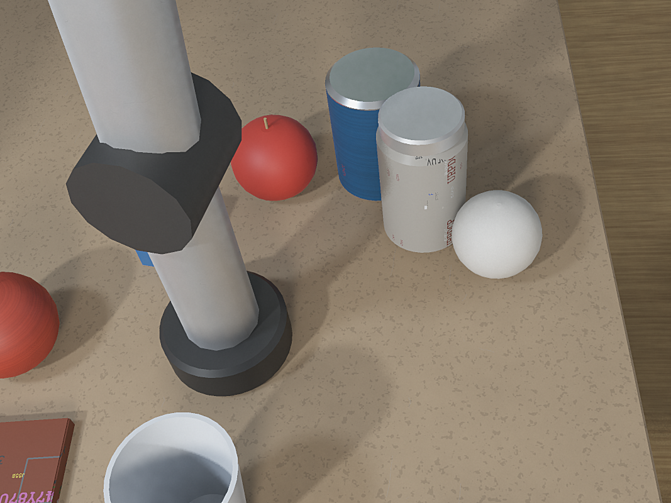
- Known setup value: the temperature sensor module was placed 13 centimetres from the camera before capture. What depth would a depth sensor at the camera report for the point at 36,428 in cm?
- 54.3 centimetres
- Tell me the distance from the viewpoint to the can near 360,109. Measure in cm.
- 57.5 centimetres
